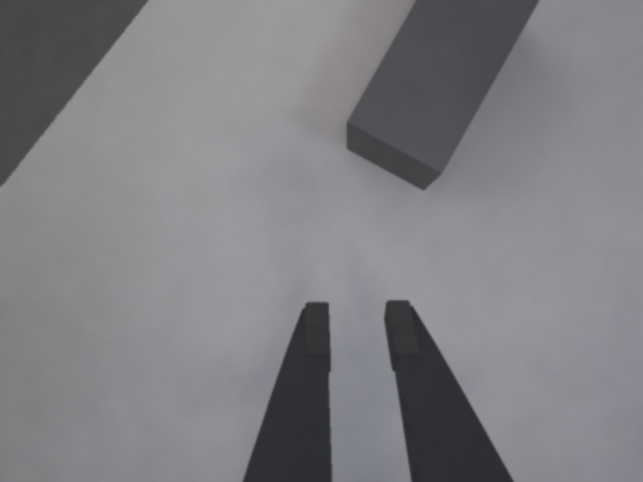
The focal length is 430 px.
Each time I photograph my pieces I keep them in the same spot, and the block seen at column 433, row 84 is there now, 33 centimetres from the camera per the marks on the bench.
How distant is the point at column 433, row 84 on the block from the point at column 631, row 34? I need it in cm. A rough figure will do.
About 22 centimetres

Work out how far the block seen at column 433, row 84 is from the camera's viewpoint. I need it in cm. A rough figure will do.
33 centimetres

